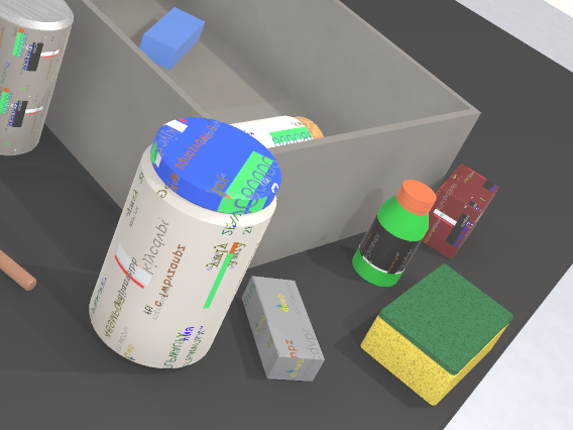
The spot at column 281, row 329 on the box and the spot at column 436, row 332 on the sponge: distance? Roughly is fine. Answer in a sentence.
Between the spot at column 281, row 329 on the box and the spot at column 436, row 332 on the sponge, the distance is 5 inches.
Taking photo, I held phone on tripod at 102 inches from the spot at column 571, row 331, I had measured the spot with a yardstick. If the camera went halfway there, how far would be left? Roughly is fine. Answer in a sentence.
It works out to 51 inches.
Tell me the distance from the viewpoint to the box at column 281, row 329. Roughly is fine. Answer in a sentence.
Relative to the camera, the box at column 281, row 329 sits at a depth of 26 inches.
